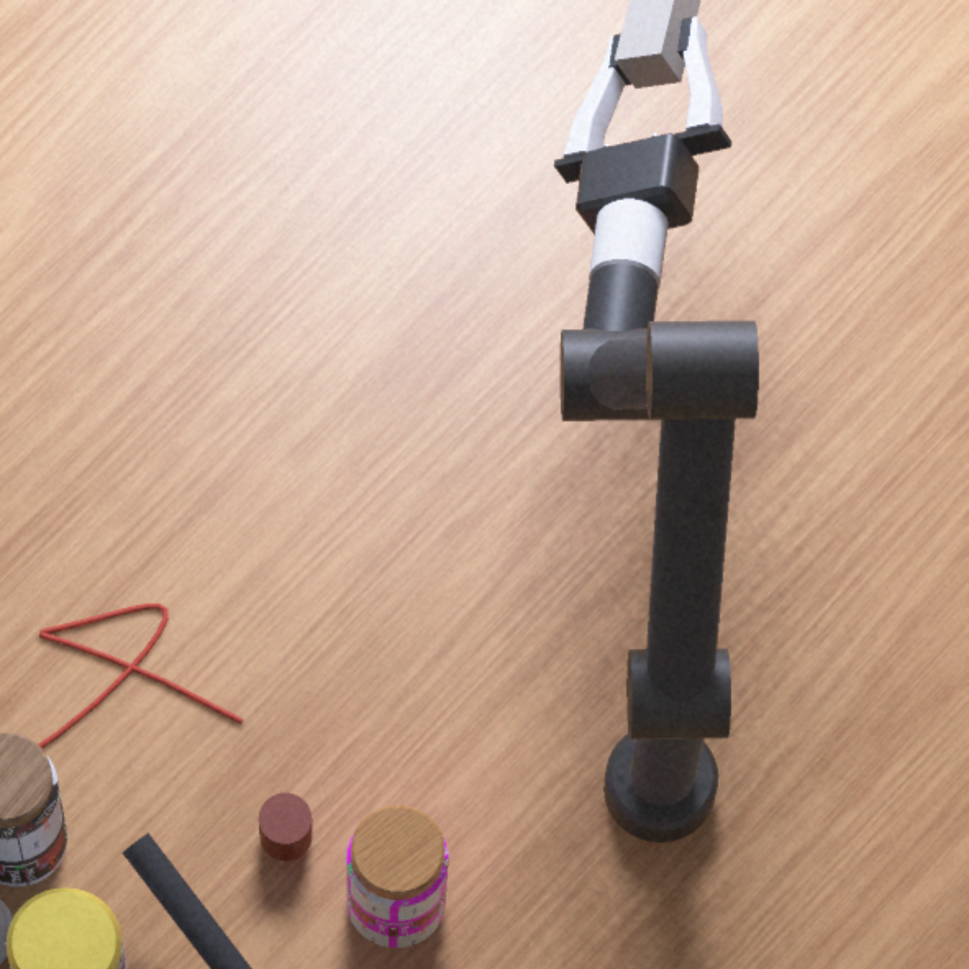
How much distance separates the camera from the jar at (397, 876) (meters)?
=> approximately 3.04 m
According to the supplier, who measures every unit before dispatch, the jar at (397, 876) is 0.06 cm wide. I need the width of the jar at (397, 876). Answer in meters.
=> Roughly 0.06 m. The 0.06 cm figure must have the wrong number or unit.
